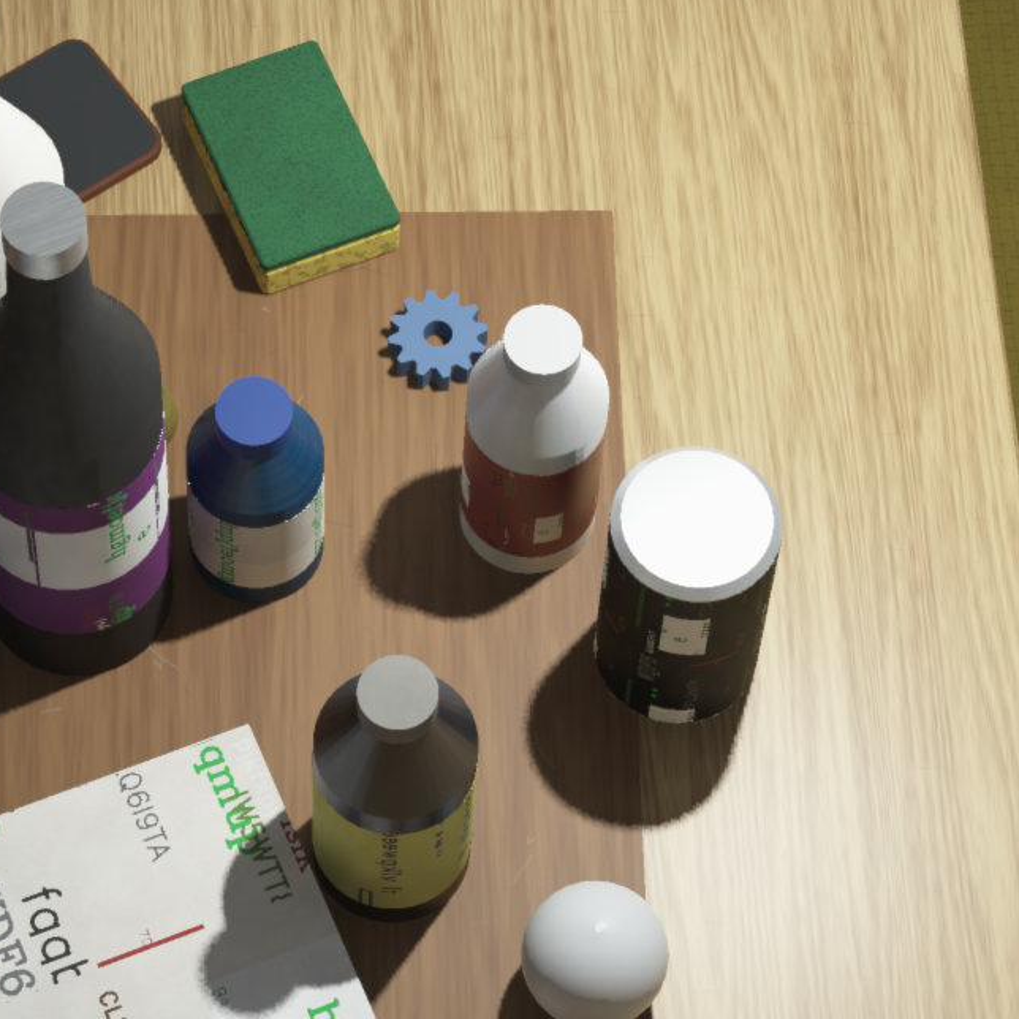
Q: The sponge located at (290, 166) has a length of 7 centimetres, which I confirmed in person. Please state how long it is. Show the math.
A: Real size = 7.0 cm (your figure)
Answer: 7.0 cm
